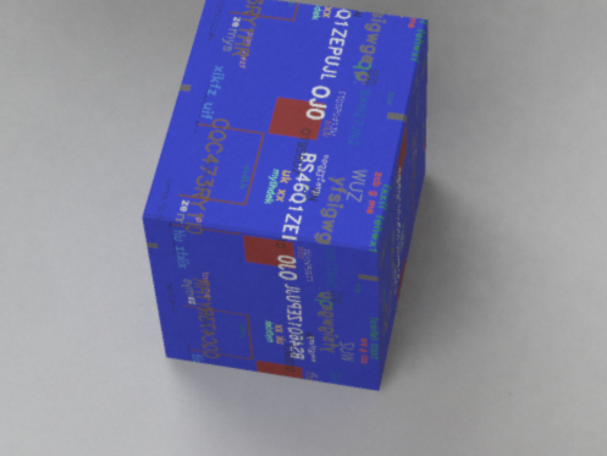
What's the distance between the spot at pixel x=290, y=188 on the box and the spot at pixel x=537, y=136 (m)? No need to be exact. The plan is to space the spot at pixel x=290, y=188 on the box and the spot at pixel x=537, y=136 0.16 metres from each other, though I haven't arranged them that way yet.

0.12 metres.

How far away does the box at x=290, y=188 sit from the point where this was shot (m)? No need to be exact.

0.56 metres.

